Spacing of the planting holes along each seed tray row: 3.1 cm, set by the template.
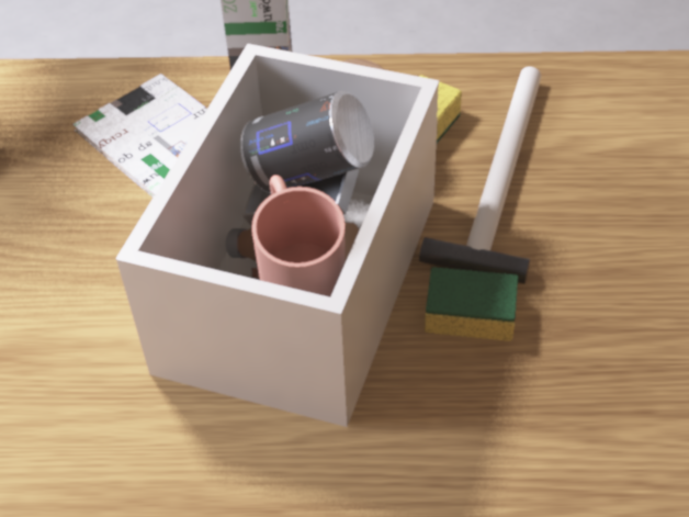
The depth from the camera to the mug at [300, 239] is 102 cm.
